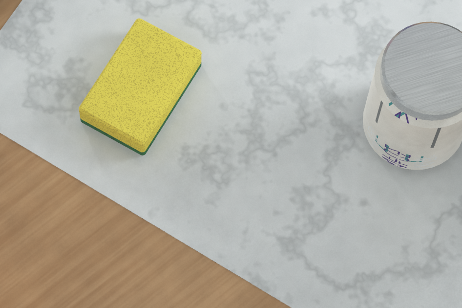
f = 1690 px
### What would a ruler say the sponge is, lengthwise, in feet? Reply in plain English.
It's about 0.3 feet long.

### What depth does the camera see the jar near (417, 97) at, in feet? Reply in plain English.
Its depth is about 4 feet.

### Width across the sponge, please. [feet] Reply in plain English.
About 0.2 feet across.

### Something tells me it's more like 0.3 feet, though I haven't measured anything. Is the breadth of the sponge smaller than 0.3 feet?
Yes

